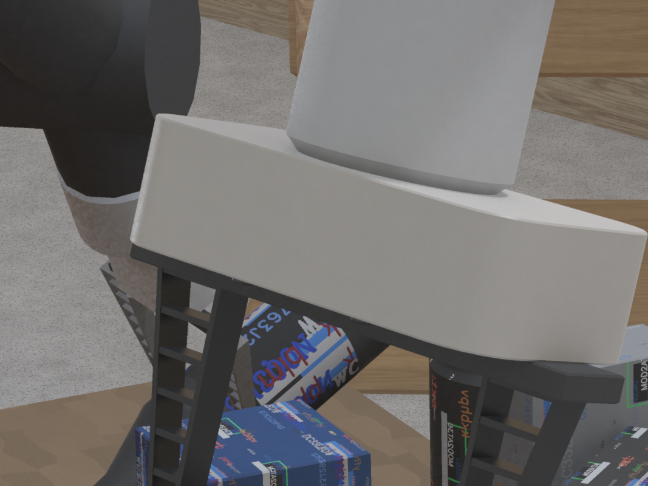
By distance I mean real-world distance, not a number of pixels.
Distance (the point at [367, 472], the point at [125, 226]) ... 25.8 centimeters
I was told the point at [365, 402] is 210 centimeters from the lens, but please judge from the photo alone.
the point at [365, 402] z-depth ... 193.7 centimeters
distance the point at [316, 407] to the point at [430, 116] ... 101.8 centimeters
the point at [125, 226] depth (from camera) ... 151.2 centimeters
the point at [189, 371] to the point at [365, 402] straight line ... 30.2 centimeters
